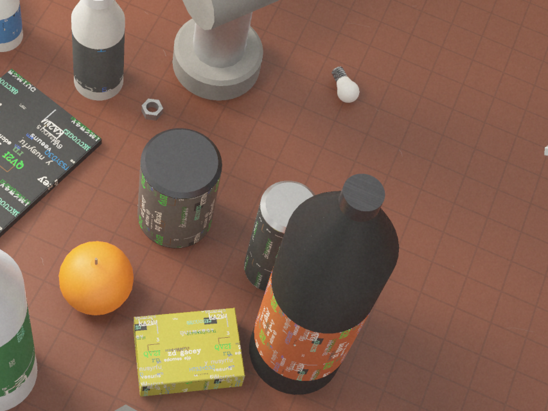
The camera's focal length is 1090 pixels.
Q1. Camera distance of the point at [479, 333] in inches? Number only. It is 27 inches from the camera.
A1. 27

